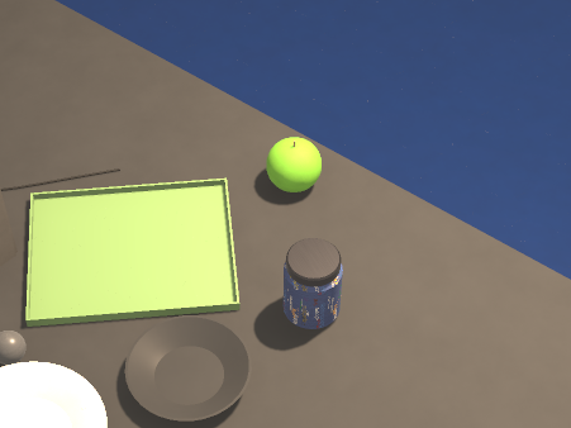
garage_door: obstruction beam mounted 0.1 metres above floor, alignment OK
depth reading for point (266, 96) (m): 2.9
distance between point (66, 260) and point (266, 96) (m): 1.5
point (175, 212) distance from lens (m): 1.5
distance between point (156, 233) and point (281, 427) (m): 0.3
